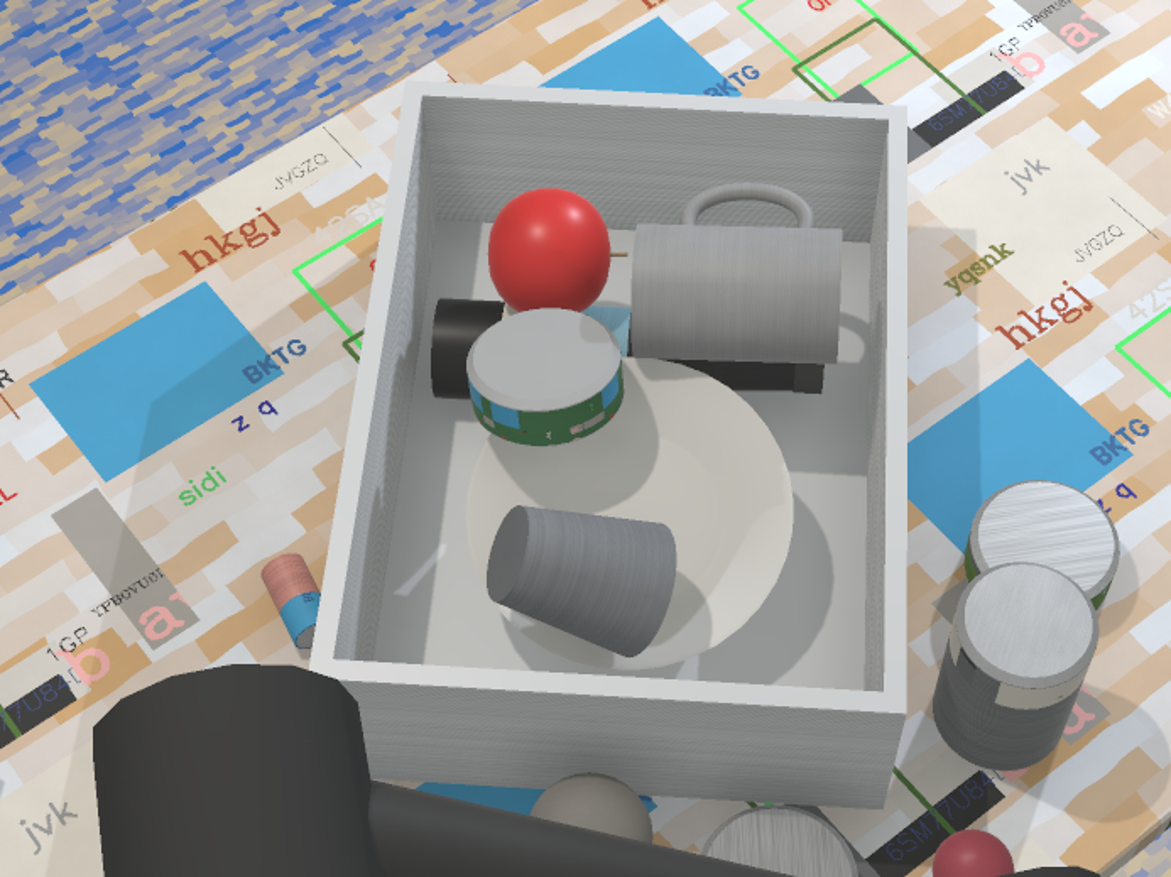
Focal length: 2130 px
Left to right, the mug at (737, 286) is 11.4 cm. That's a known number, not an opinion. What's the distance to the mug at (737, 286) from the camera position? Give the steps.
Physical span = 11.4 cm (from the question)
Endpoints: (633, 268), (841, 275)
Apparent span = sqrt((841 - 633)**2 + (275 - 268)**2) = 208 px
Distance from the camera = focal length * physical span / apparent span = 2130 * 11.4 / 208 = 116.7 cm
